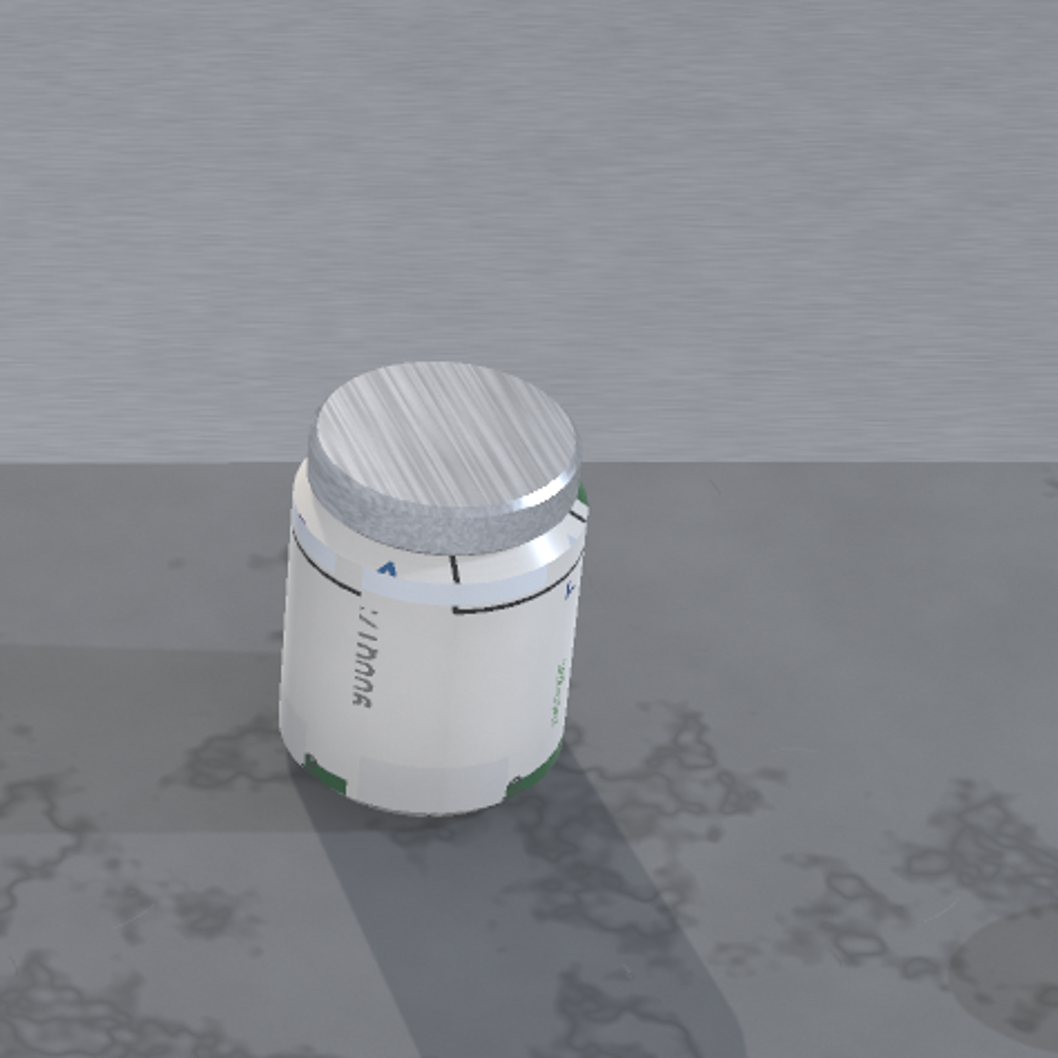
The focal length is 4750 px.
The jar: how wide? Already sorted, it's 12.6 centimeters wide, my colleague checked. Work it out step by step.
True span ≈ 12.6 cm (from the question)
There's nothing to calculate: the width is 12.6 cm.
